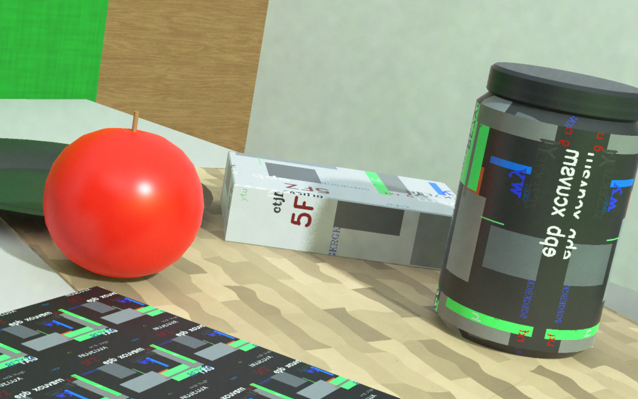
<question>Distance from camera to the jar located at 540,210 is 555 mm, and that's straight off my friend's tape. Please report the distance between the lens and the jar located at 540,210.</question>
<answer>That's given as 555 mm.</answer>
